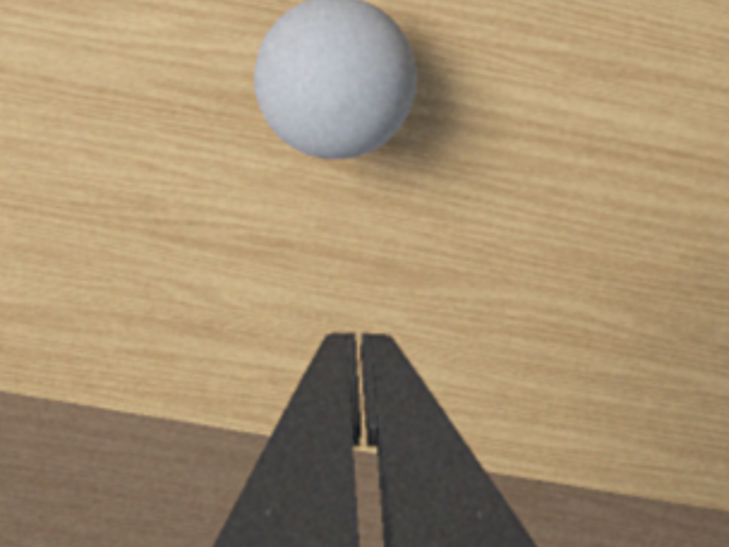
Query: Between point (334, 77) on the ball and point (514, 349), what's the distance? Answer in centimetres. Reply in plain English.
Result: roughly 18.4 cm
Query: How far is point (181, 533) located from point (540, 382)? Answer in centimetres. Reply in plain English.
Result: I get 157.2 cm.
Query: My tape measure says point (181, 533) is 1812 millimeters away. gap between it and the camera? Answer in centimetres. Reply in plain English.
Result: That's 181.2 cm.
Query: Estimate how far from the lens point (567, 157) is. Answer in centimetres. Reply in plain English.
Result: The camera is 34.5 cm from point (567, 157).
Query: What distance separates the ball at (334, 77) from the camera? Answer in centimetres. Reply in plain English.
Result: The depth is 26.4 cm.
